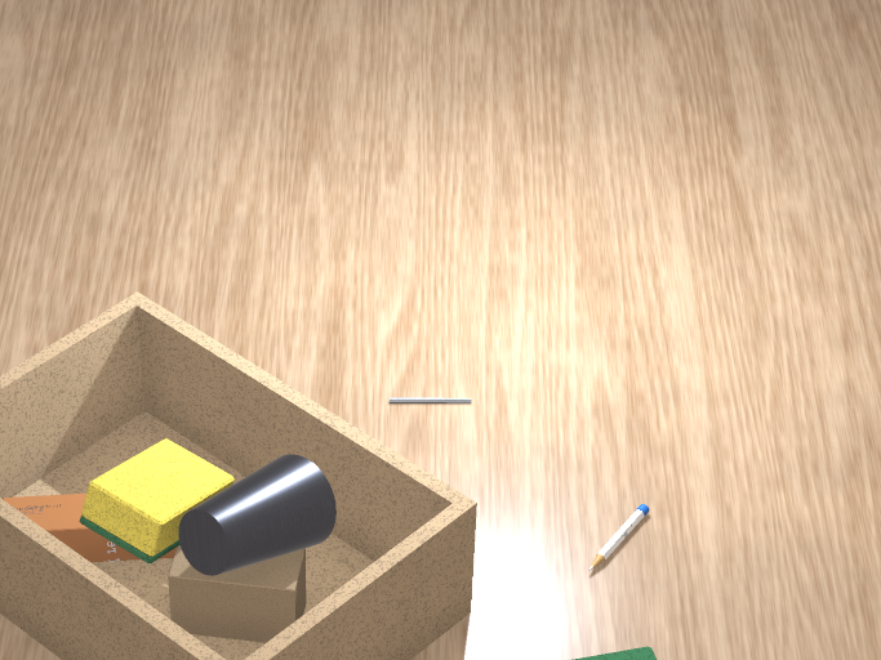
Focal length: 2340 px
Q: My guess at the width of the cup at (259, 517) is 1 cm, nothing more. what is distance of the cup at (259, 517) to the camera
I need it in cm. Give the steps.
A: Actual size: about 6.4 cm
Edge pixels: (235, 483), (278, 555)
Size in the image = sqrt((278 - 235)^2 + (555 - 483)^2) = 84 px
Depth = focal length * actual size / size in the image = 2340 * 6.4 / 84 = 178.3 cm
